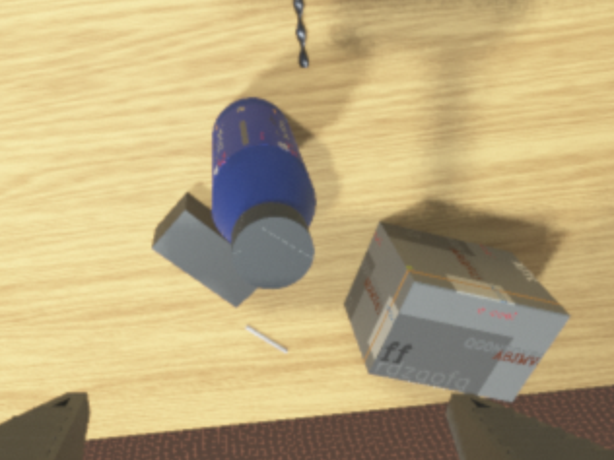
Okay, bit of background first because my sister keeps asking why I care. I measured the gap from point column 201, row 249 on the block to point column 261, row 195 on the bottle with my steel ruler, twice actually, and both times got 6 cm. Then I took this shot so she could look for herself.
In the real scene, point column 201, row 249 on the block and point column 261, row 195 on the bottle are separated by 6 cm, point to point.
